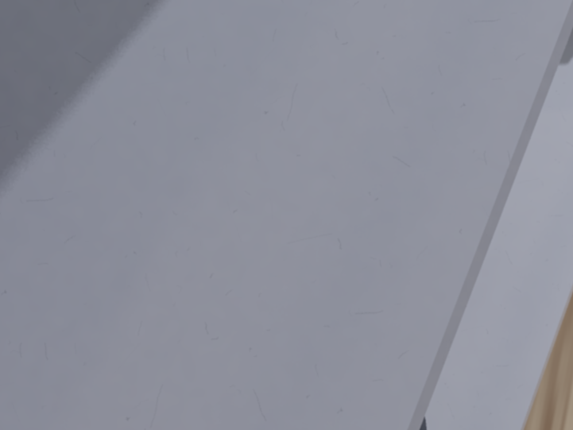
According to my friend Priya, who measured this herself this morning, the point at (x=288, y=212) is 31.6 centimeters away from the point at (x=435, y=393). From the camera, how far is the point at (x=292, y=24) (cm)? 33.1
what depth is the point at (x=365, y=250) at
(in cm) 31.2
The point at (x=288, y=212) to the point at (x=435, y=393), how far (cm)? 31.6
